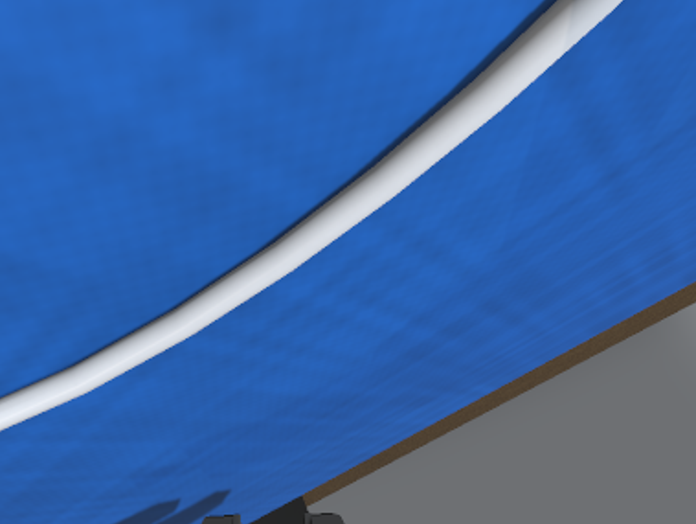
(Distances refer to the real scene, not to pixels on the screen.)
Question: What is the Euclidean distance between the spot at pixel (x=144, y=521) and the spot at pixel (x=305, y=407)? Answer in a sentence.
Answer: I get 0.063 meters.

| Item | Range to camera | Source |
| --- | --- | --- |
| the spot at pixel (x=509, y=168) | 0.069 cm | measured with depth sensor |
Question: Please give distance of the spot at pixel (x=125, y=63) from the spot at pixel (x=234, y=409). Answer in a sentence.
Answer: It comes to 0.071 meters.

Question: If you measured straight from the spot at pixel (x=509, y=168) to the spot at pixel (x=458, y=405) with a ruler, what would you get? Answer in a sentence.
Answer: They're about 0.107 meters apart.

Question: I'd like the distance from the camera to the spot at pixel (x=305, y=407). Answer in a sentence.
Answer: It's about 0.111 meters away.

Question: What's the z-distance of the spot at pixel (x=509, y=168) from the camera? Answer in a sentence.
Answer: I think there's been a mix-up: it looks like 0.069 meters, not 0.069 cm.

